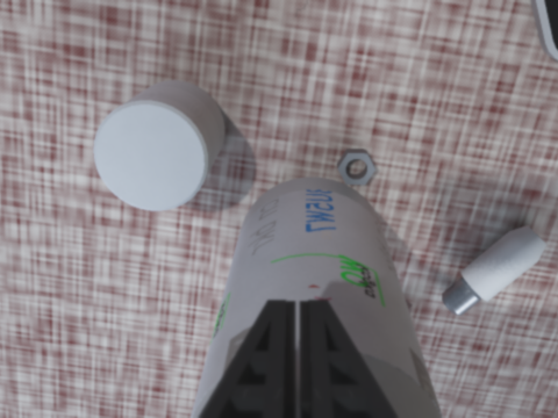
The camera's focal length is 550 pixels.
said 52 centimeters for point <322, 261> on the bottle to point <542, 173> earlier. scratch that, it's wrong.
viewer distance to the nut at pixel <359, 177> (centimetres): 21.5
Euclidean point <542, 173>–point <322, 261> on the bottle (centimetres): 11.6
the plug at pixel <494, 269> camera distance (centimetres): 21.7
